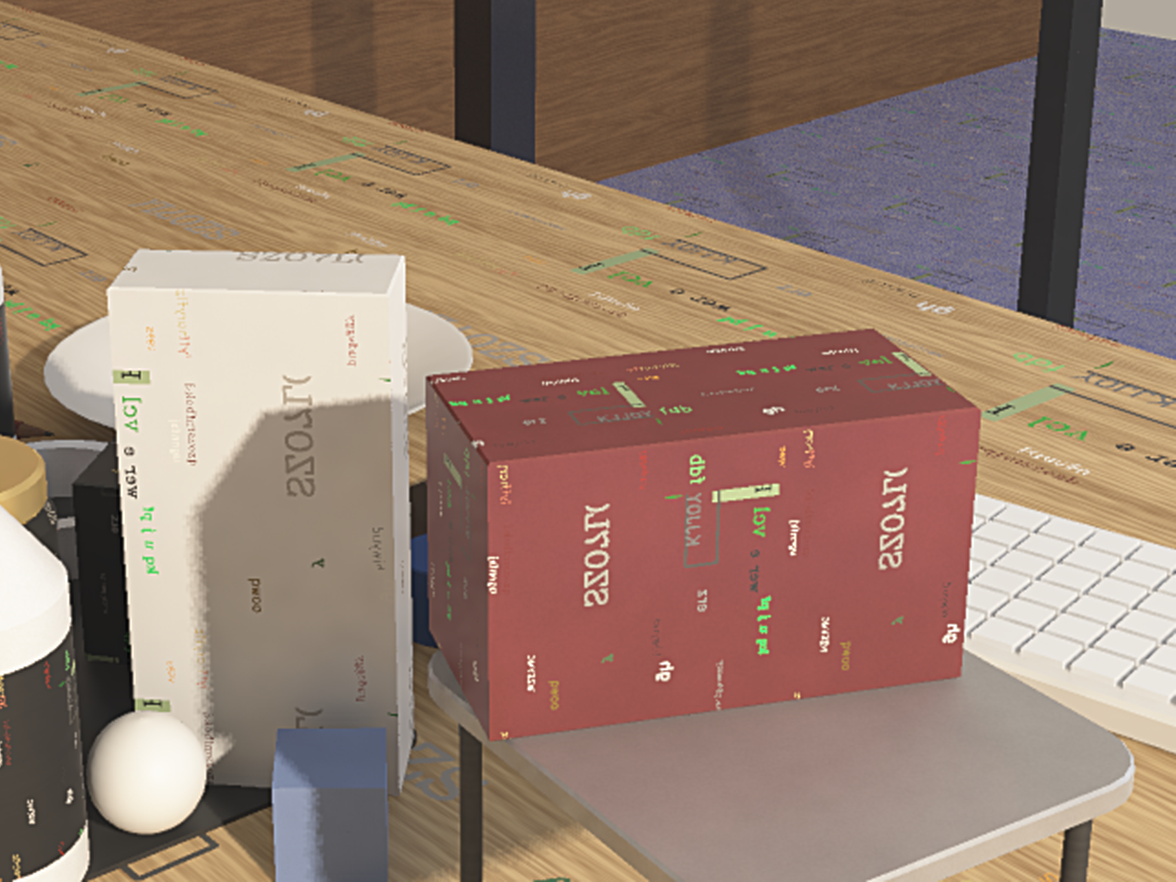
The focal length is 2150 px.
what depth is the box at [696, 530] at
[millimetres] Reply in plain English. Roughly 548 mm from the viewpoint.
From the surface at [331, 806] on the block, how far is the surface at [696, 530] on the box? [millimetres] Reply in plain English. Approximately 188 mm.
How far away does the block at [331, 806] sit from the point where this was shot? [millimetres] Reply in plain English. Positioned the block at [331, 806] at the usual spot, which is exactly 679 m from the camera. That 679 m doesn't fit this picture. I'd estimate 679 mm.
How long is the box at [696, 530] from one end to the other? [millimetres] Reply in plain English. Somewhere around 145 mm.
